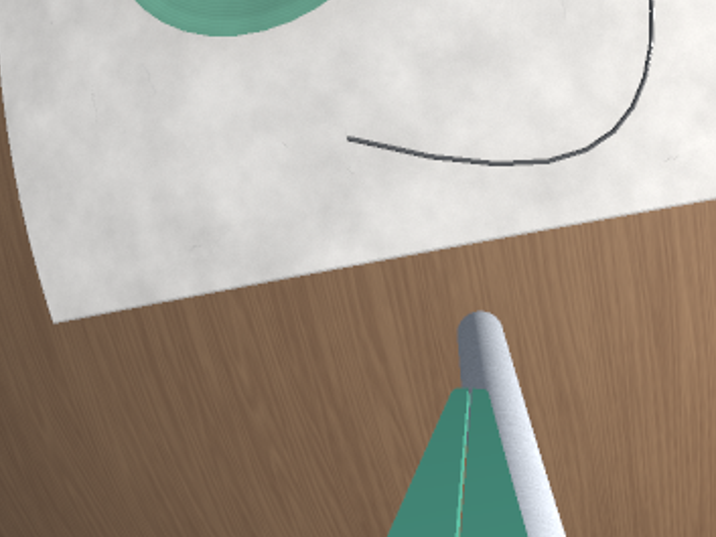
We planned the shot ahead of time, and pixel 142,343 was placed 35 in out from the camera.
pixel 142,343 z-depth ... 35 in.
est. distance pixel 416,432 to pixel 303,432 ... 7 in.
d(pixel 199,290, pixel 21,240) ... 31 in.
